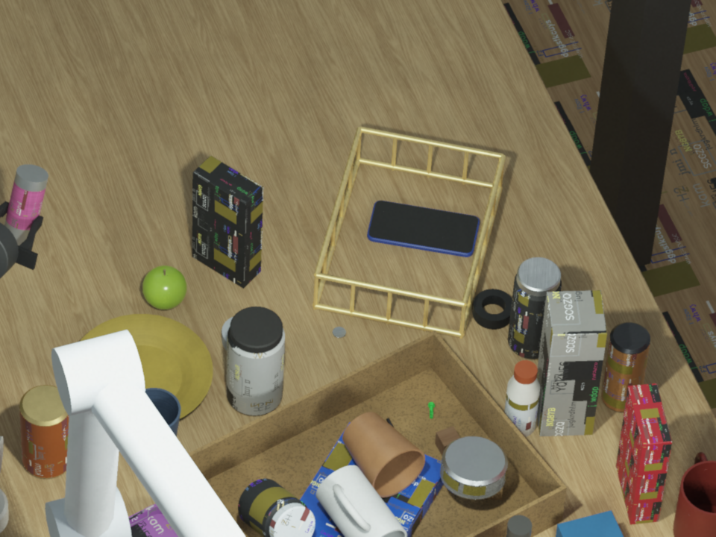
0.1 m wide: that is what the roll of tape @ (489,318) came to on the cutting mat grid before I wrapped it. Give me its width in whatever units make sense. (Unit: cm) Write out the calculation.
Physical size ≈ 10.0 cm (as stated)
No estimate is needed, so the answer is 10.0 cm.
